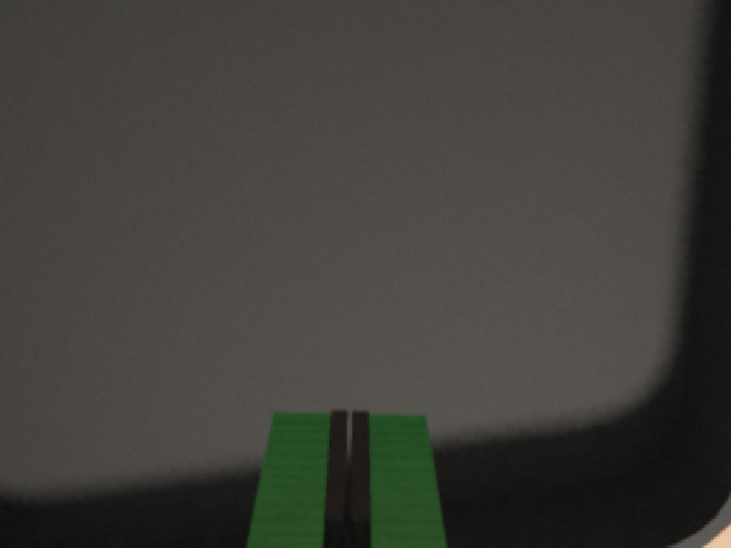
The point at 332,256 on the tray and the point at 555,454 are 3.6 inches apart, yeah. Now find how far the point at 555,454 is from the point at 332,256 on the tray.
3.6 inches
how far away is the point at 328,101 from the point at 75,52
2.2 inches
